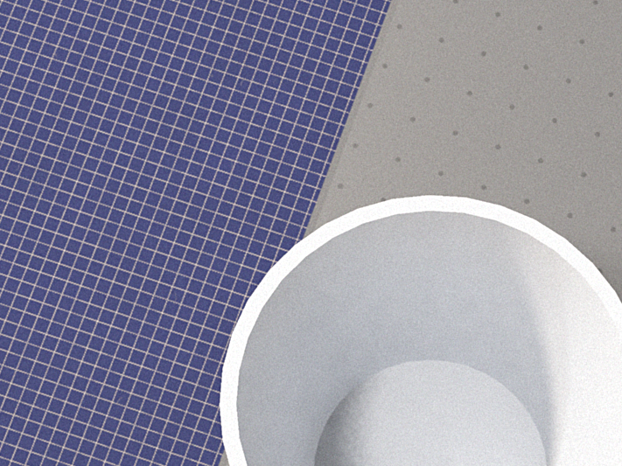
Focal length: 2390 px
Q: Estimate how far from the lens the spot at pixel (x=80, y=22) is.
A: 56.2 inches
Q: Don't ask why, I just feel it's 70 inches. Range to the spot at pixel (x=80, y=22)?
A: 56.2 inches
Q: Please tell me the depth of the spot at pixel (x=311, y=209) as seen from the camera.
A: 54.7 inches
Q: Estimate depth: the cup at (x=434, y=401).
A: 21 inches
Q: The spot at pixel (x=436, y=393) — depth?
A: 21 inches
